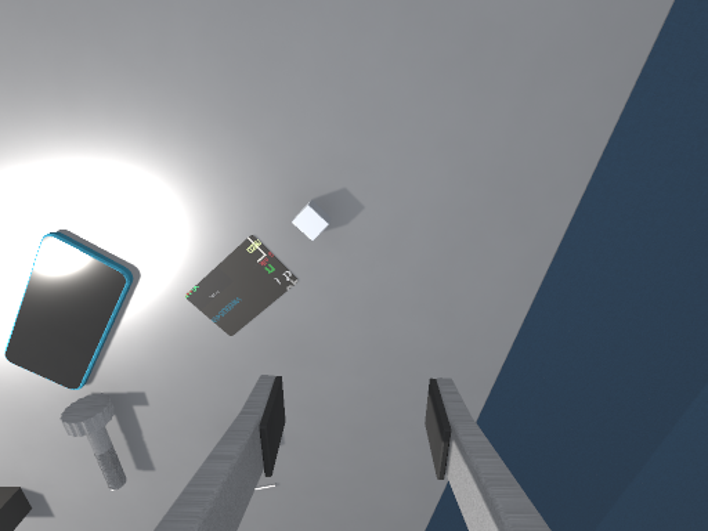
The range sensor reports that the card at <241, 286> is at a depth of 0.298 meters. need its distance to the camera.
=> 0.298 meters.
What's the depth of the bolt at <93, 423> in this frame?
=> 0.319 meters.
